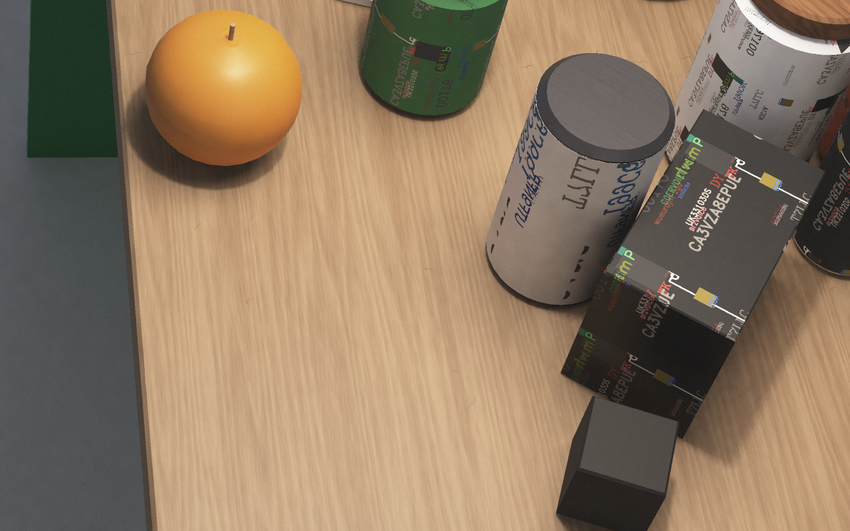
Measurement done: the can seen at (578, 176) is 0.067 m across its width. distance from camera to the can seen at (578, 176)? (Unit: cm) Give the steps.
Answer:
Actual size ≈ 6.7 cm (from the question)
Opposite edges: (513, 157), (642, 201)
Size in the image = √((642 - 513)² + (201 - 157)²) = 136 px
Focal length ≈ 1960 px
Distance = focal length × actual size / size in the image = 1960 × 6.7 / 136 = 96.6 cm
